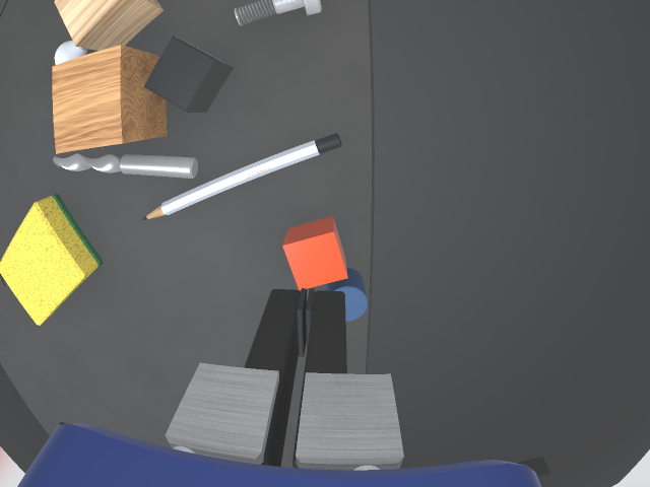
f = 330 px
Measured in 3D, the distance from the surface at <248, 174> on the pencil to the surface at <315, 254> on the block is 6.1 cm.
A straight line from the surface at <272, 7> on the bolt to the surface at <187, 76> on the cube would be 6 cm long.
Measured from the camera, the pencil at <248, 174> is 18.5 cm away.
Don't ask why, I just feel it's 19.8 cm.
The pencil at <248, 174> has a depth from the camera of 18.5 cm.
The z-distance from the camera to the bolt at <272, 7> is 14.4 cm.
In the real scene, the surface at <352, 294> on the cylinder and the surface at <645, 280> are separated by 202.6 cm, point to point.
